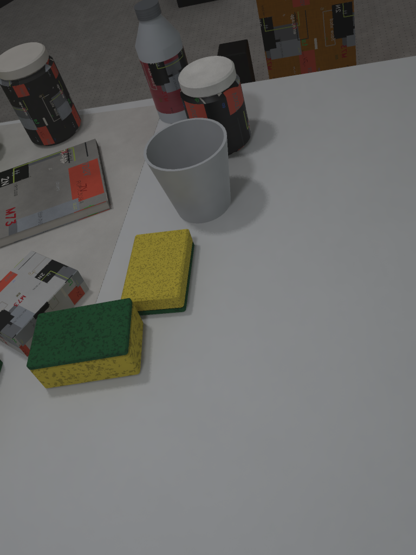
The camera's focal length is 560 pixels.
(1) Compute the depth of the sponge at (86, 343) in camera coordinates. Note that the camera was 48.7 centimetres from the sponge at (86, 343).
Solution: 48.7 centimetres
